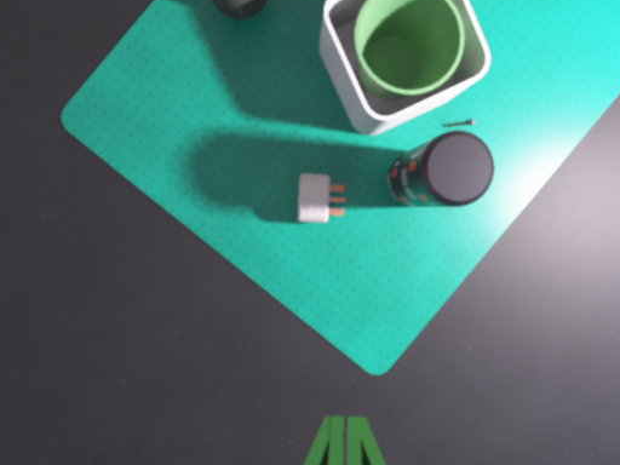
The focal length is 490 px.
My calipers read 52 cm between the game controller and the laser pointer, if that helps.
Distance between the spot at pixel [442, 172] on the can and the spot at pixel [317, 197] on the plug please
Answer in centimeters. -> 12.9 cm
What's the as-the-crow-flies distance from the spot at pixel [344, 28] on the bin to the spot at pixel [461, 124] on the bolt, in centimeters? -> 14.1 cm
